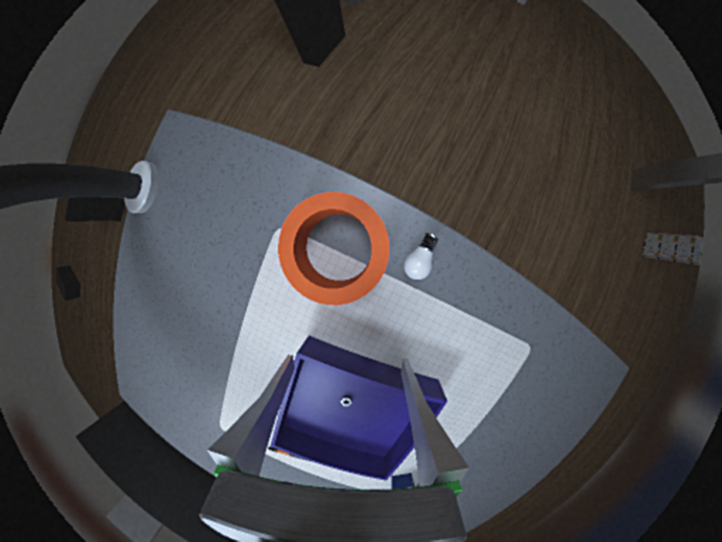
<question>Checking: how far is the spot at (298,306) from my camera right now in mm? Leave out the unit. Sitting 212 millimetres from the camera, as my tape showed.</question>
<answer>212</answer>
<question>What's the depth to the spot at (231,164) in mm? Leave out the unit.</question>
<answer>198</answer>
